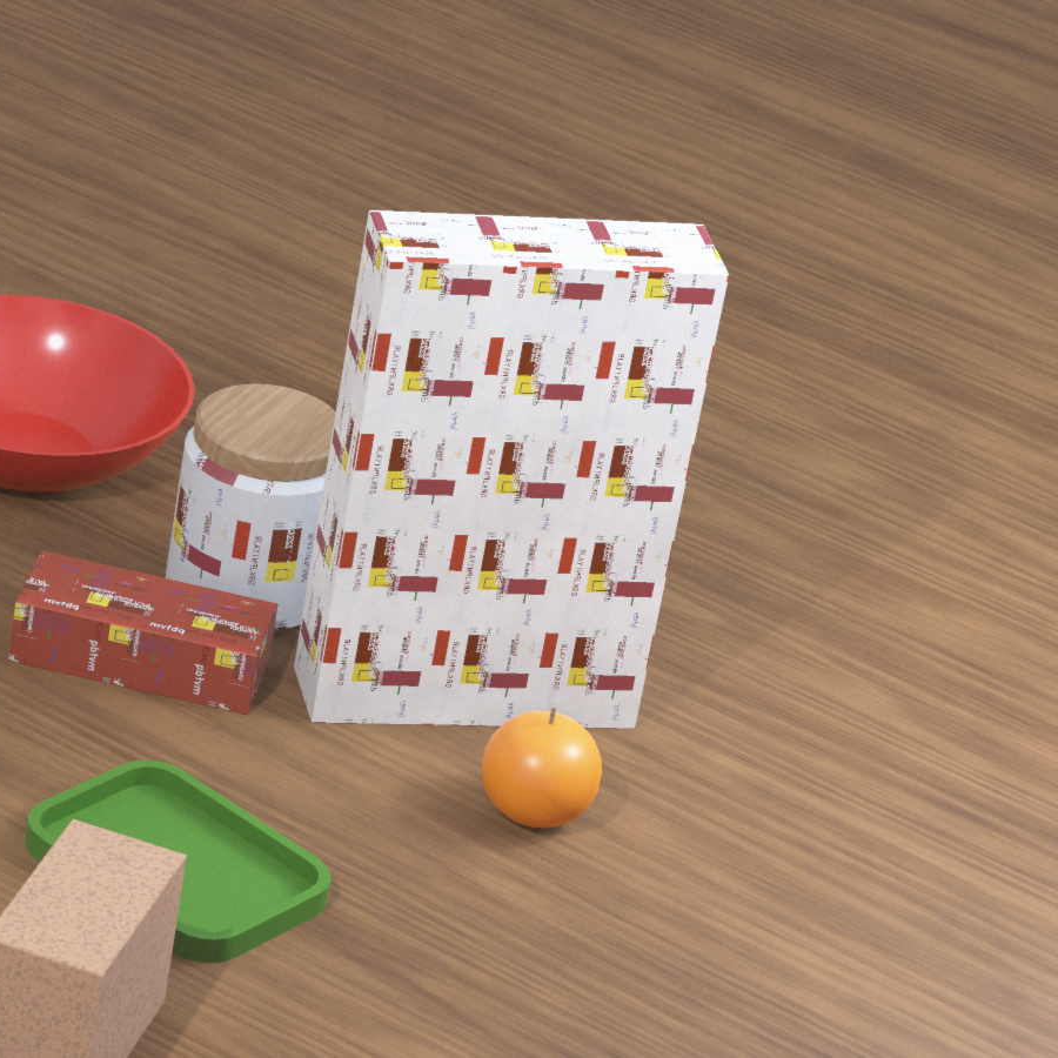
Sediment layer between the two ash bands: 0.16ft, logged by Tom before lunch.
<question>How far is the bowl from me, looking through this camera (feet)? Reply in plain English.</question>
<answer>It's 9.3ft away.</answer>
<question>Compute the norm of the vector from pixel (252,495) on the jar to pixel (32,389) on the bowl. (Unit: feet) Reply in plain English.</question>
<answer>Close to 0.9ft.</answer>
